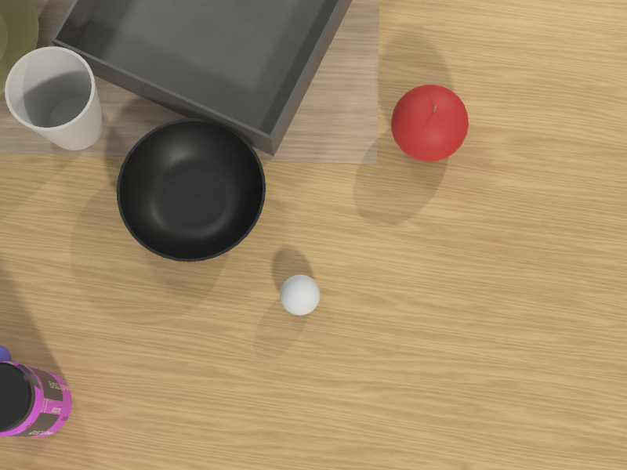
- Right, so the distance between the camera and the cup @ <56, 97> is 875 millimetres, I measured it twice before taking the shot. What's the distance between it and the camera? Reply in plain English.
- 875 millimetres.
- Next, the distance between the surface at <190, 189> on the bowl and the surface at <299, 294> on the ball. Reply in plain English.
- 151 millimetres
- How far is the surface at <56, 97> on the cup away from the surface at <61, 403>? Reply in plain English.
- It comes to 290 millimetres.
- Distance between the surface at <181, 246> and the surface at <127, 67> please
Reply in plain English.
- It comes to 190 millimetres.
